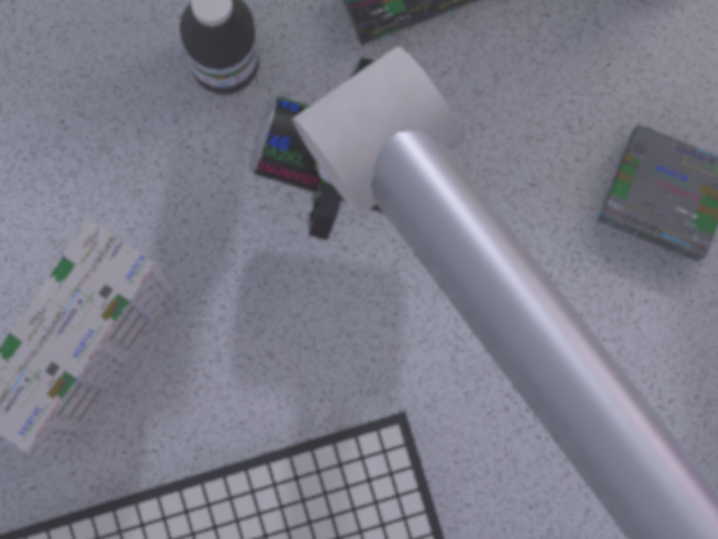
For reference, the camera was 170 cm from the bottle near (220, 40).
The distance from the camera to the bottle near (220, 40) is 170 cm.
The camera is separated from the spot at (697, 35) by 189 cm.
